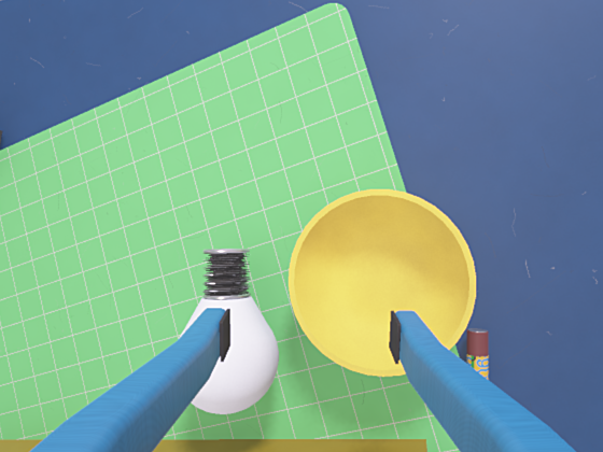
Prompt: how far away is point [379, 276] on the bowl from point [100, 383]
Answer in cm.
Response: About 19.8 cm.

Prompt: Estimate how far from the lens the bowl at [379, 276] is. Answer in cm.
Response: About 22.7 cm.

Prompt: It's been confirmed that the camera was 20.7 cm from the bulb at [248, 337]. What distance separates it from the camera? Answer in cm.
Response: 20.7 cm.

